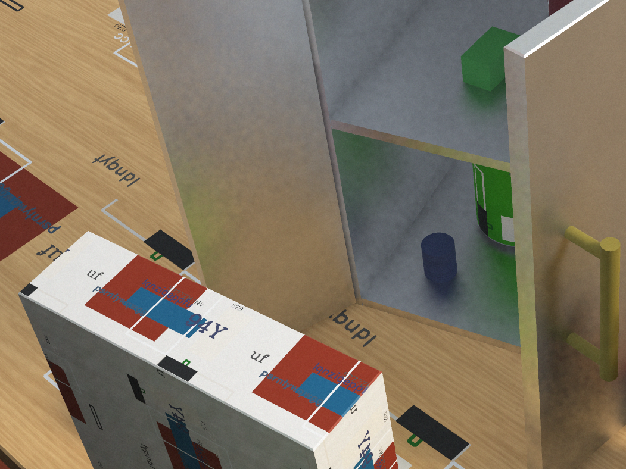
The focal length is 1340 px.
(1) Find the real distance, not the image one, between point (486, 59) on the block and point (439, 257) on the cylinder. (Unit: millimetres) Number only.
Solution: 182
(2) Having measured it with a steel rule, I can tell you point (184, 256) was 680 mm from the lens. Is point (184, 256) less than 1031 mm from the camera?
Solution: Yep
